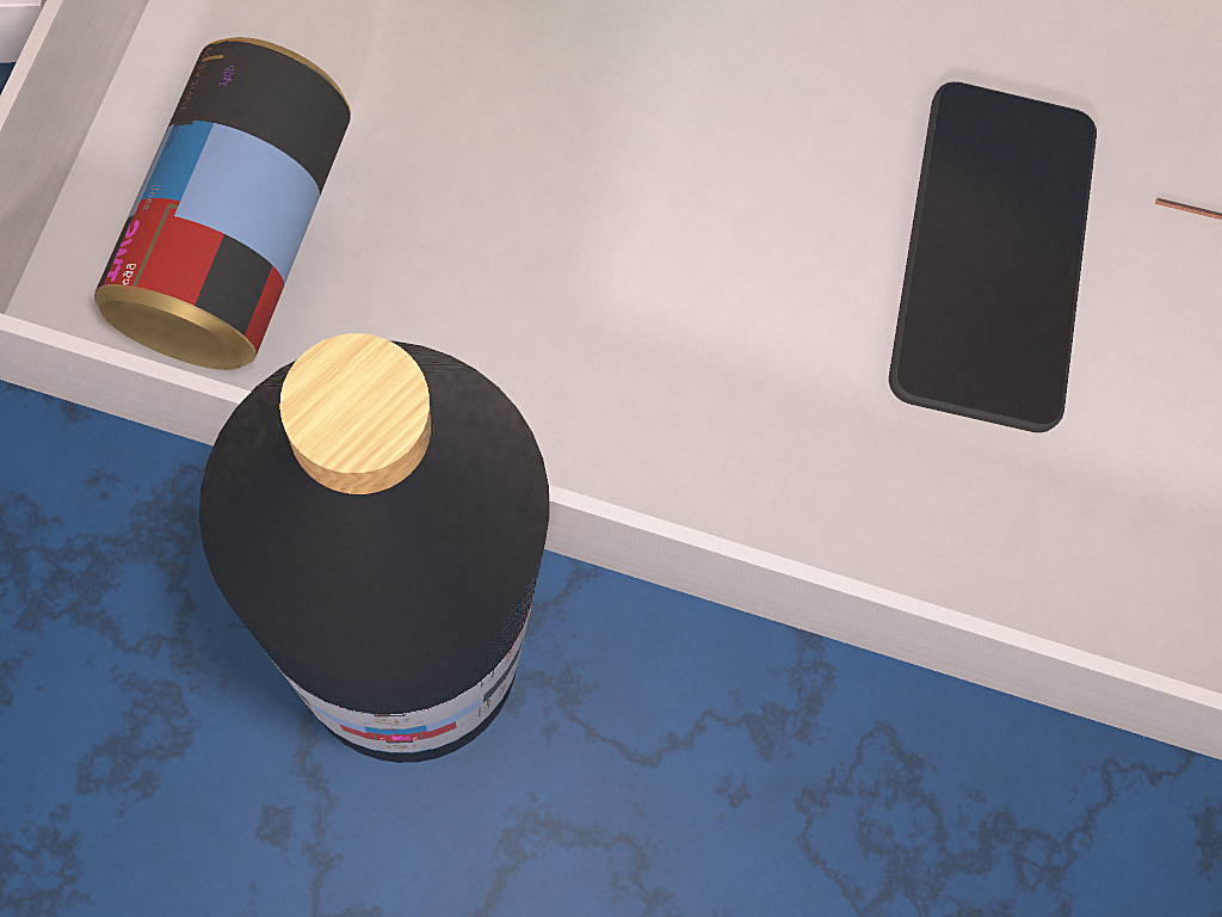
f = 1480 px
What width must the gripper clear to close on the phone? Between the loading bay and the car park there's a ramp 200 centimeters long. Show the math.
Distance ≈ 66.1 cm
Edges: (909, 243), (1080, 270)
Size in pixels = √((1080 − 909)² + (270 − 243)²) = 173 px
Physical size = distance × size in pixels ÷ focal length = 66.1 × 173 ÷ 1480 = 7.7 cm
